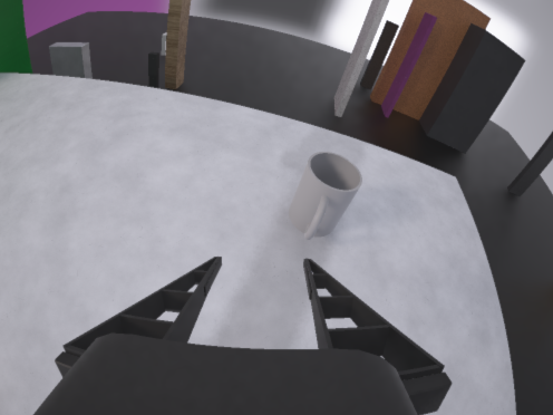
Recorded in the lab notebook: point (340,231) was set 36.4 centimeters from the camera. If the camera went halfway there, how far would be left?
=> 18.2 centimeters
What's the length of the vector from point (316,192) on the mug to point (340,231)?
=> ~9.2 centimeters
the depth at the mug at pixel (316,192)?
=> ~29.9 centimeters
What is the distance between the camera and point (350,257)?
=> ~34 centimeters
